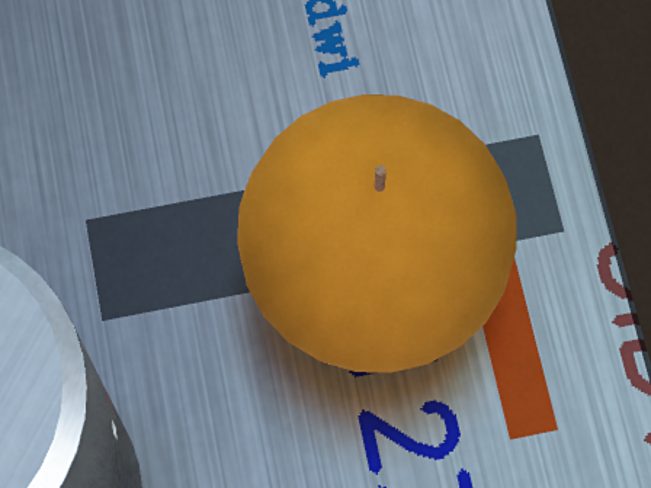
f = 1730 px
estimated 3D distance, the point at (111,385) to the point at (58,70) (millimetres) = 93
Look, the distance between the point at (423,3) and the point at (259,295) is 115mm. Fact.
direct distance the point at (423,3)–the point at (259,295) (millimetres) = 115
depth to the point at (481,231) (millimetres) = 407
